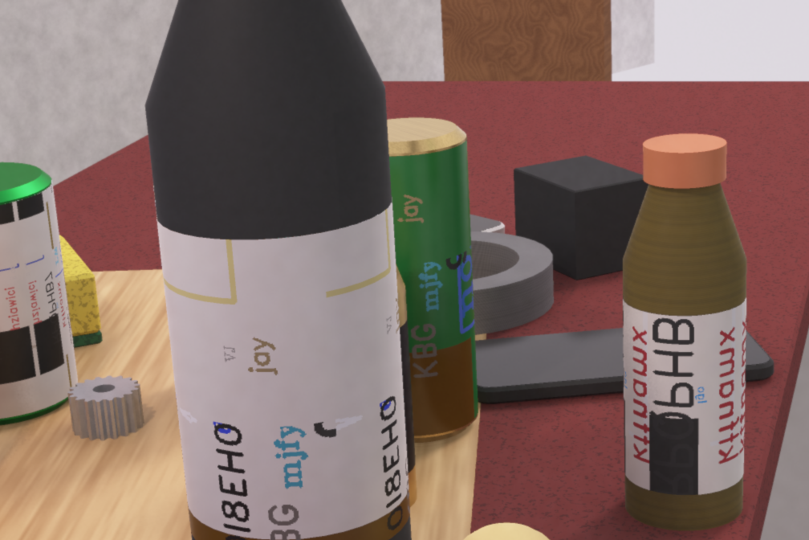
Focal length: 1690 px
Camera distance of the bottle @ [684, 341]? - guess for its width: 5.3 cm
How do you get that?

Real size: about 4.5 cm
Endpoints: (623, 332), (745, 332)
Size in the image = 745 - 623 = 122 px
Distance from the camera = focal length * real size / size in the image = 1690 * 4.5 / 122 = 62.3 cm
